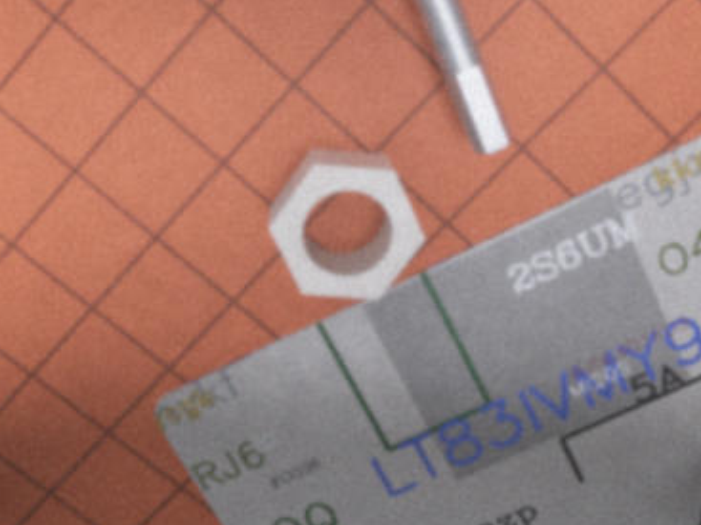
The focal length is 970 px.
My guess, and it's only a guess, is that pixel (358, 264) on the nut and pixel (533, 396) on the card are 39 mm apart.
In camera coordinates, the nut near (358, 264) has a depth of 120 mm.
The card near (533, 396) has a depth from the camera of 132 mm.
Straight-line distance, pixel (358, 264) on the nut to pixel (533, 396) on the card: 32 mm.
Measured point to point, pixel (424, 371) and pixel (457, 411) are 8 mm apart.
